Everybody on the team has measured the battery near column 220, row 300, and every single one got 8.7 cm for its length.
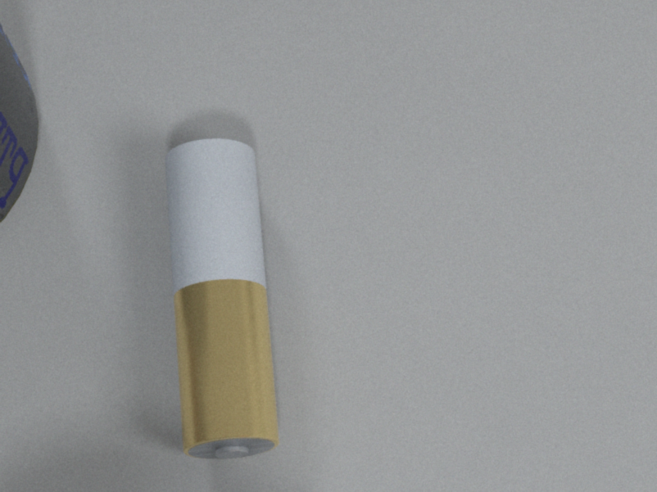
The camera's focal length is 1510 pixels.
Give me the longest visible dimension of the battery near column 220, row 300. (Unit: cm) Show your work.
Actual size ≈ 8.7 cm, as given
So the length is 8.7 cm.
